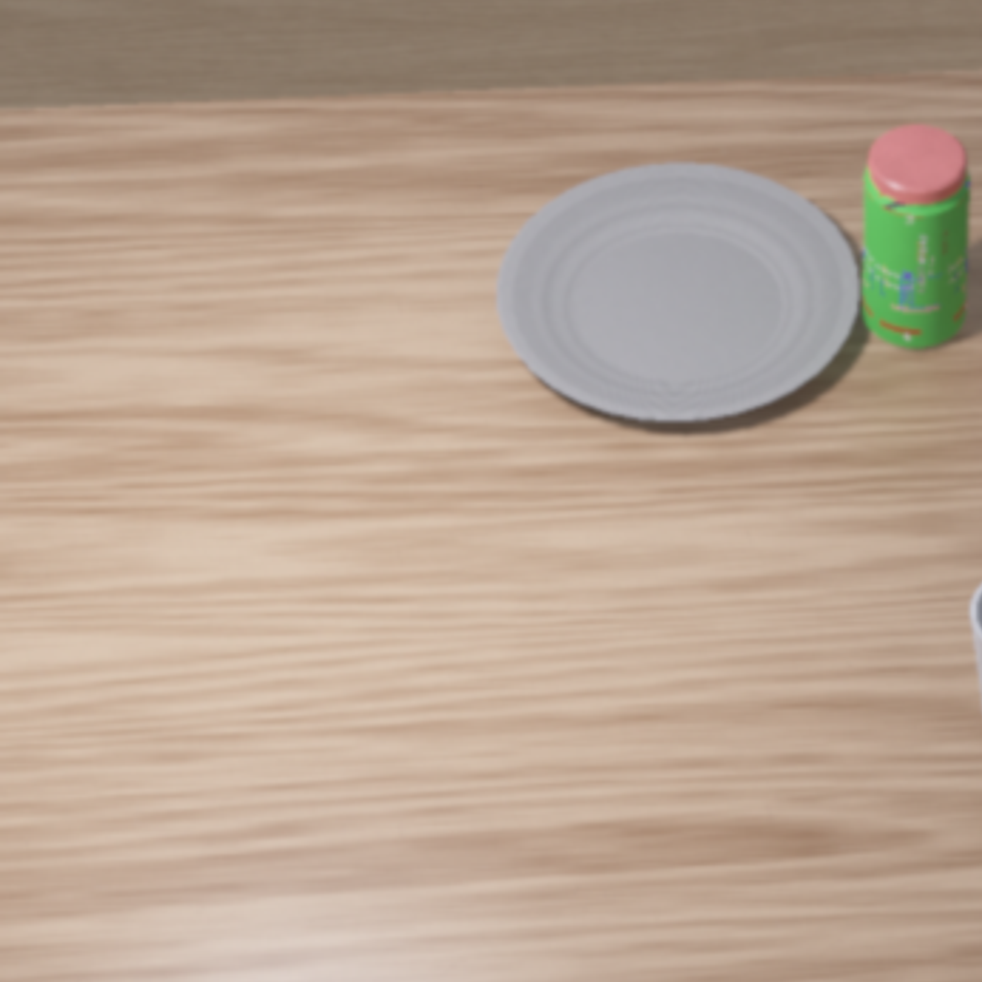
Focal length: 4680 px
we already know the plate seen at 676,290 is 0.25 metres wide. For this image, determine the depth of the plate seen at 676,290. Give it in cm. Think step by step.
Actual span ≈ 25.0 cm (given)
Edges: (498, 290), (858, 290)
Span in pixels = 858 - 498 = 360 px
Depth = focal length × actual span / span in pixels = 4680 × 25.0 / 360 = 325.0 cm
